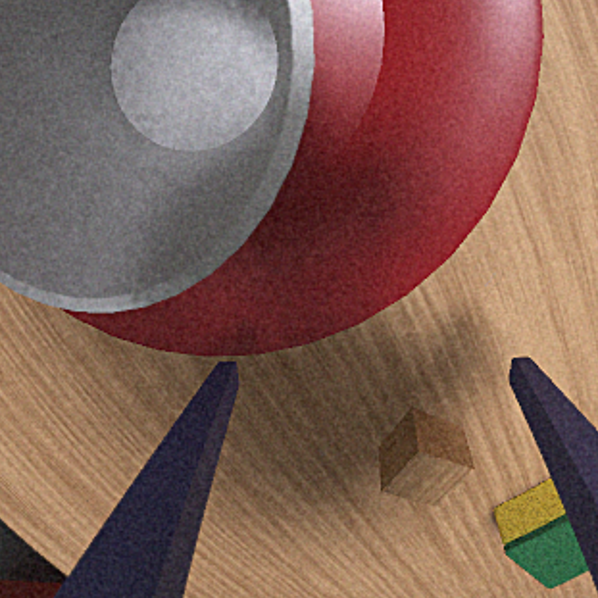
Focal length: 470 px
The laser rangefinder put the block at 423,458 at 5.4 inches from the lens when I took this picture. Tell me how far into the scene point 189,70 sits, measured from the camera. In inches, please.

That's 4.2 inches.

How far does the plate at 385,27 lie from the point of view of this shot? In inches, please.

3.9 inches from the camera.

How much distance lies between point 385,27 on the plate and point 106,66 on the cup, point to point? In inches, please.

It comes to 2.8 inches.

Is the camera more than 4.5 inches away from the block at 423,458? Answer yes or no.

Yes

